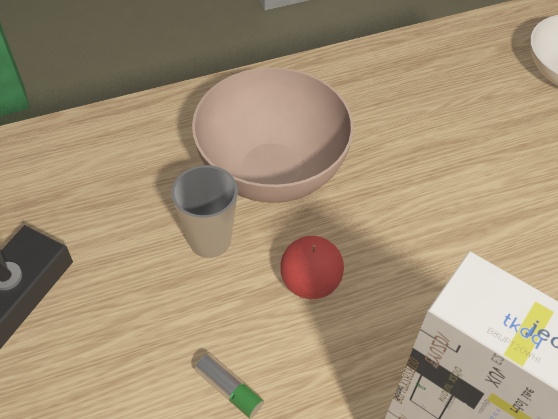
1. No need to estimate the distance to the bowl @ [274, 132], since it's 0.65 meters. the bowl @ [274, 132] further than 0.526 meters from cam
Yes.
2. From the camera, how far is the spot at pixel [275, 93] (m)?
Around 0.64 meters.
